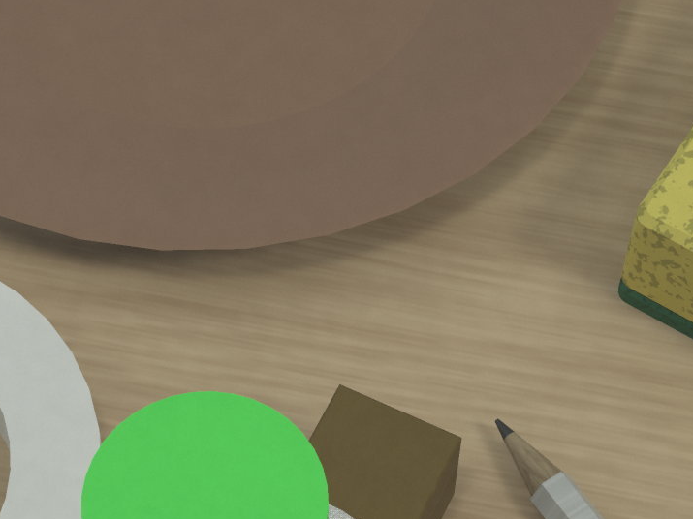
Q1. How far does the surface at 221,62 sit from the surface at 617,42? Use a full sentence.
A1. A string stretched from the surface at 617,42 to the surface at 221,62 would measure 4 in.

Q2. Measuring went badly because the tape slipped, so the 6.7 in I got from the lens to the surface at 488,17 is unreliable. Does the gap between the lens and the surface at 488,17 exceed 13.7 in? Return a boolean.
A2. true

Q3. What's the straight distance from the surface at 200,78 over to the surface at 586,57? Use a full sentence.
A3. Measured point to point, the surface at 200,78 and the surface at 586,57 are 3.8 in apart.

